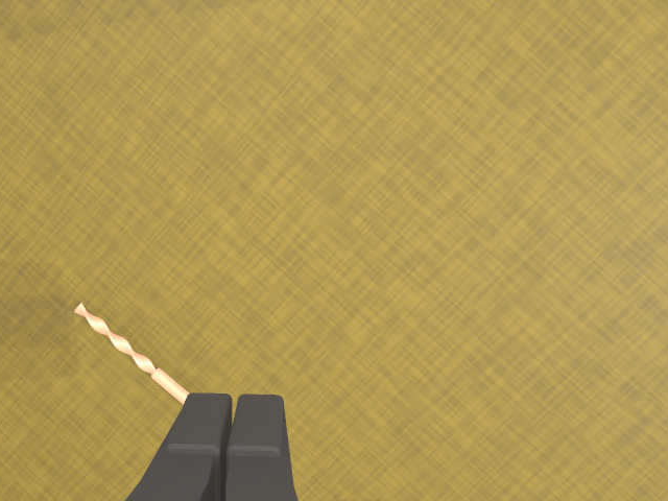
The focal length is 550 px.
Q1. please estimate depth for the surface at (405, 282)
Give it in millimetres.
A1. approximately 179 millimeters

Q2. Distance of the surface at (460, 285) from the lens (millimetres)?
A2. approximately 178 millimeters

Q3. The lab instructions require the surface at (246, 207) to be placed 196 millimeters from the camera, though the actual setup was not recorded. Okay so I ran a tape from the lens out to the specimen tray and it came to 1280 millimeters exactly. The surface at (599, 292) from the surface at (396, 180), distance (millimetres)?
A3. approximately 72 millimeters

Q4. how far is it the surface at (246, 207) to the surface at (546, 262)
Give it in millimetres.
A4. approximately 96 millimeters

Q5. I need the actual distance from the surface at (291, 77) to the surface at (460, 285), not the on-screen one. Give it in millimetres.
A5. approximately 85 millimeters

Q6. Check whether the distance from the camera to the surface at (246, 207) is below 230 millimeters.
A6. yes

